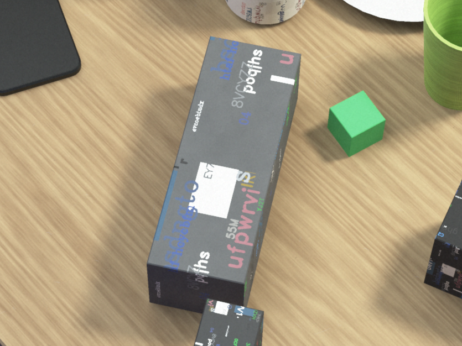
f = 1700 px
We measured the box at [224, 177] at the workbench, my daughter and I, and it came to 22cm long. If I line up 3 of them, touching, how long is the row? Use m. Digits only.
0.66
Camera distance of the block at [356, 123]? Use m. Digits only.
1.38
